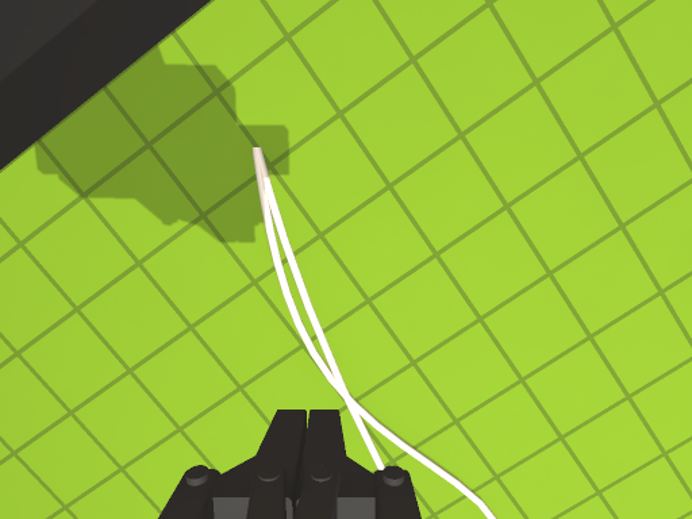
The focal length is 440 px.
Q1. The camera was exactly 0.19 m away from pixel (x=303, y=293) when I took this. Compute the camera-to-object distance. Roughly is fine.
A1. 0.19 m

